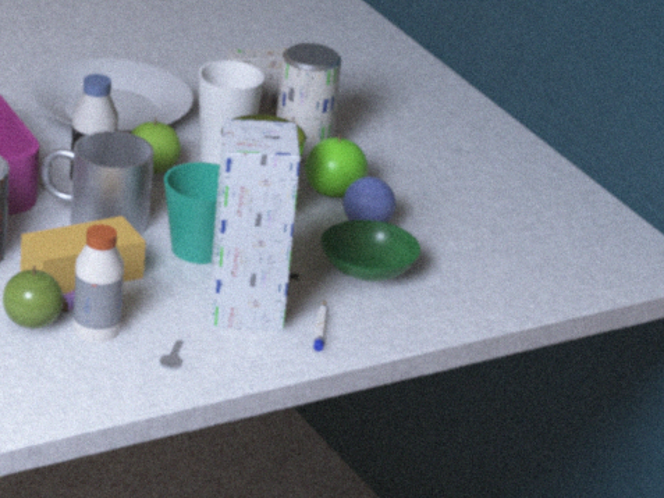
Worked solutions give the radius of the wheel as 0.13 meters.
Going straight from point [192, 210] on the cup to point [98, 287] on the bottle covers 0.18 meters.
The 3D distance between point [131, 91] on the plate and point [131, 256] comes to 0.43 meters.
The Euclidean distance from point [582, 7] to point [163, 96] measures 0.5 meters.
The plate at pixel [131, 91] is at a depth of 3.16 meters.
